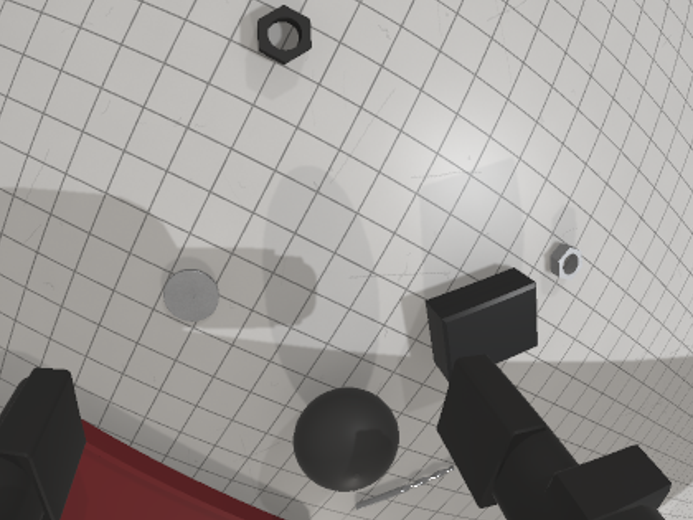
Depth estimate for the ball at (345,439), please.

14.9 centimetres.

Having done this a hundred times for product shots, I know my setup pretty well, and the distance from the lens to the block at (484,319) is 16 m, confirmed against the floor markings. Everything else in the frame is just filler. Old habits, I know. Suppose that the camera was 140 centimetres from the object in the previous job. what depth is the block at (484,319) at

16 m can't be right. It looks like about 16.4 centimetres.

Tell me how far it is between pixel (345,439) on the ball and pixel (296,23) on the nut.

13.4 centimetres.

